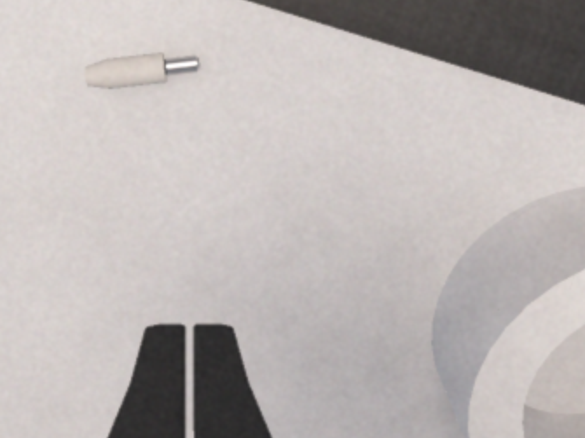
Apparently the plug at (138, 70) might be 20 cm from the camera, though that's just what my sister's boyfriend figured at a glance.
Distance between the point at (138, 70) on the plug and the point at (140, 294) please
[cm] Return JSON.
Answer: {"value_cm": 8.4}
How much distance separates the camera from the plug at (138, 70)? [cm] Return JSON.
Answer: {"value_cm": 26.6}
